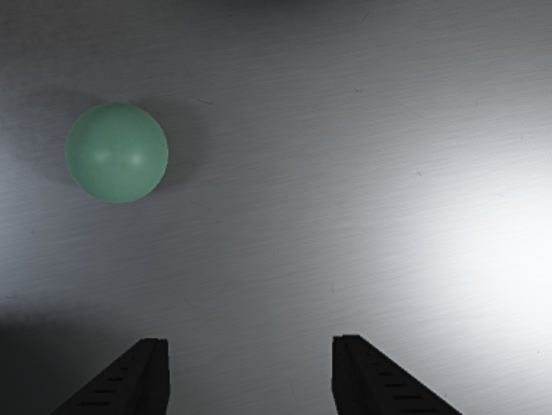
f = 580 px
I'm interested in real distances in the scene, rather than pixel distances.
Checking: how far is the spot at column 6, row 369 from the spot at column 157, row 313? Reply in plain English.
Straight-line distance, the spot at column 6, row 369 to the spot at column 157, row 313: 0.073 metres.
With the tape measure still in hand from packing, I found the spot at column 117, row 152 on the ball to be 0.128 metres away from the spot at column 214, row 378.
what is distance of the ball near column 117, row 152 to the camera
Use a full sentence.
The camera depth at the ball near column 117, row 152 is 0.227 metres.
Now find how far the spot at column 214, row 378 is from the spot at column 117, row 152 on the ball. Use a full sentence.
Going straight from the spot at column 117, row 152 on the ball to the spot at column 214, row 378 covers 0.128 metres.
